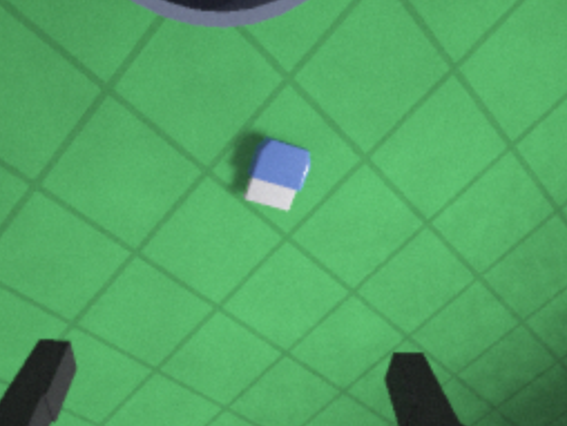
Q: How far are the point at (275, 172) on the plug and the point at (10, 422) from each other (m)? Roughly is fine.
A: 0.16
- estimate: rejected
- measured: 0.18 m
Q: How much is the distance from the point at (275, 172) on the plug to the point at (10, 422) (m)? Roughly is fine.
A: 0.18
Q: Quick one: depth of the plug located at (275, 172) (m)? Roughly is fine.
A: 0.26
